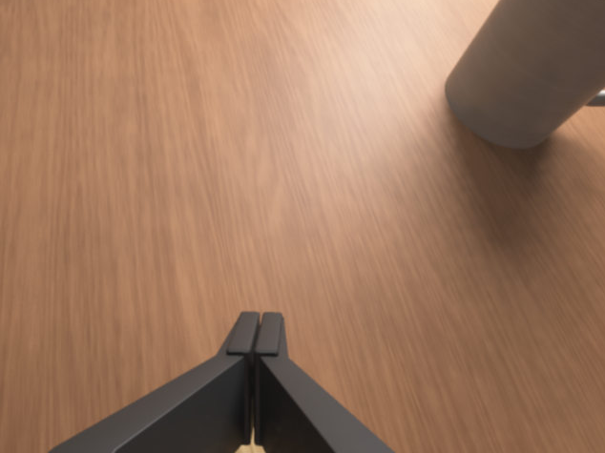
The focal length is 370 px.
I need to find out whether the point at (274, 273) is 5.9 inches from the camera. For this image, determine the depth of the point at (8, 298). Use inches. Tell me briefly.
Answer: It's 5.6 inches away.
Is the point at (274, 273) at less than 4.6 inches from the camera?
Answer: nope
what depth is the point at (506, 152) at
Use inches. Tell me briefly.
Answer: About 9.3 inches from the camera.
